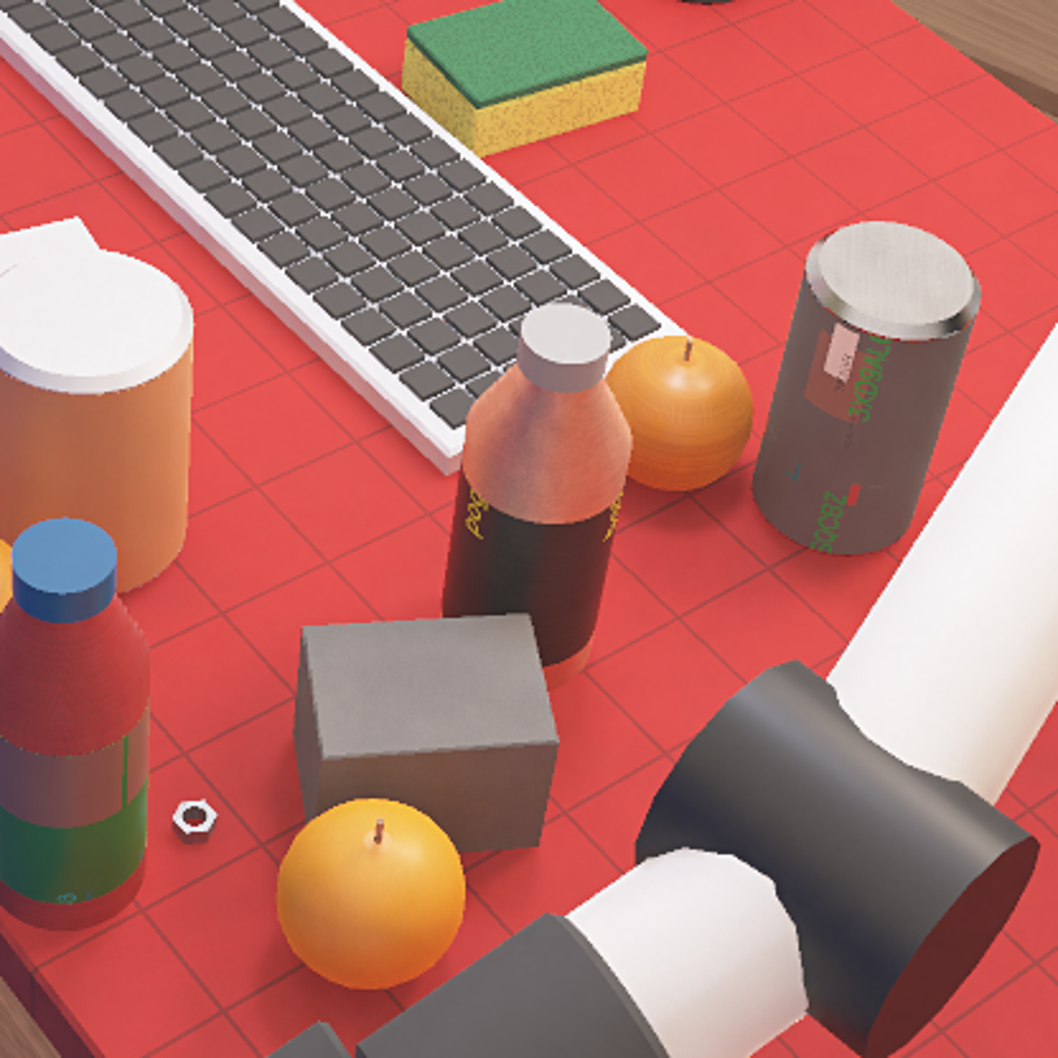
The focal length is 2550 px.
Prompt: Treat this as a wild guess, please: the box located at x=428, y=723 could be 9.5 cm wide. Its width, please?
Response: 9 cm

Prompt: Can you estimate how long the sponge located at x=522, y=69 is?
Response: 10.4 cm

